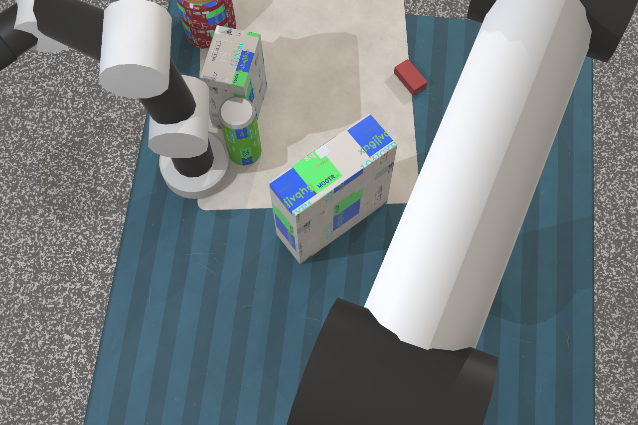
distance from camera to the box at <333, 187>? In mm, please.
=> 1111
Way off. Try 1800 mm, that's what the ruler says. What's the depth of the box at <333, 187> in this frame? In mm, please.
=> 1800
